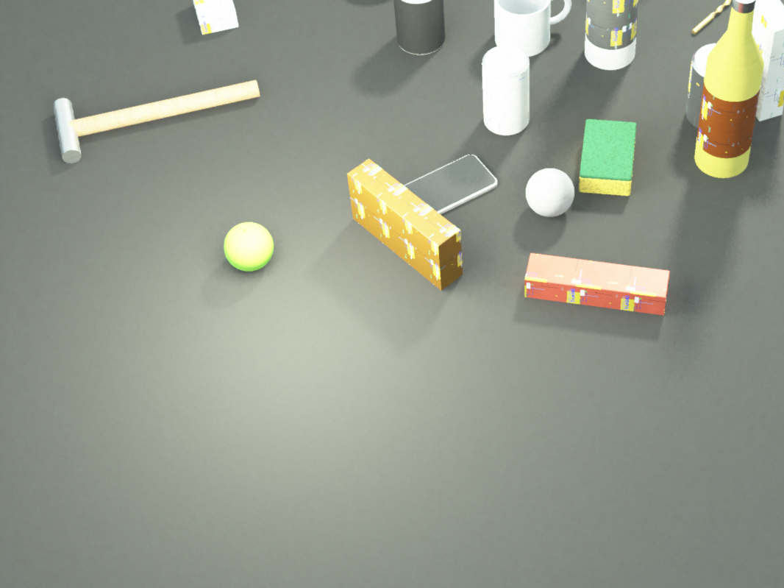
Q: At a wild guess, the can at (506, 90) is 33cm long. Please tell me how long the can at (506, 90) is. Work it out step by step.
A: Depth ~ 220.9 cm
Edge pixels: (505, 45), (505, 135)
Size in the image = 135 - 45 = 90 px
Focal length ~ 1550 px
Physical size = depth * size in the image / focal length = 220.9 * 90 / 1550 = 12.8 cm
